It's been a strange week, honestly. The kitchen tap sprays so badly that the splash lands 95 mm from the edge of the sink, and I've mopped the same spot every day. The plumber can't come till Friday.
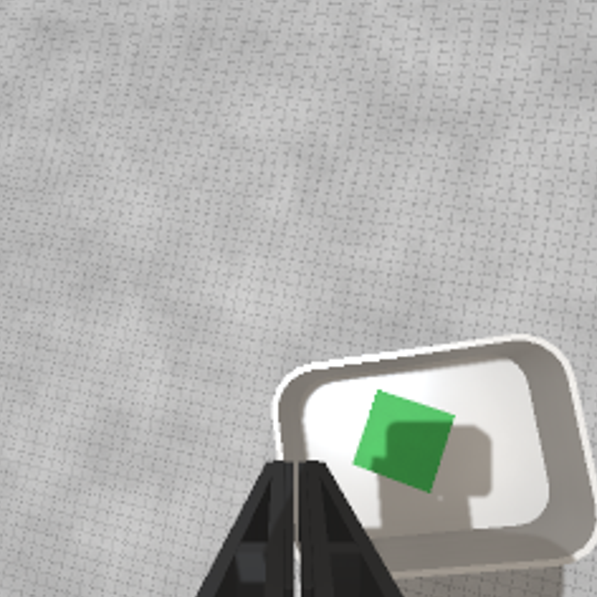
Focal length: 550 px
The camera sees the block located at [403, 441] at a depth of 336 mm.
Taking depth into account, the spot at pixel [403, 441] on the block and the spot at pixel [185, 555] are 188 mm apart.
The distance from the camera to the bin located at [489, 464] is 375 mm.
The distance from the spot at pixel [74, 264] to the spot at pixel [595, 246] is 397 mm.
